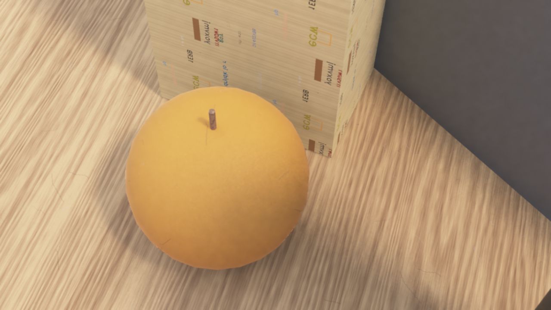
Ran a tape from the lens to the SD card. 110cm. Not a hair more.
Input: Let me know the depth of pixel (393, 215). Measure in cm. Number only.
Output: 34.8
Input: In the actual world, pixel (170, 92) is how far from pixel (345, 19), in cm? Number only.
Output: 12.2
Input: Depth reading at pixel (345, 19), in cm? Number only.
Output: 28.8
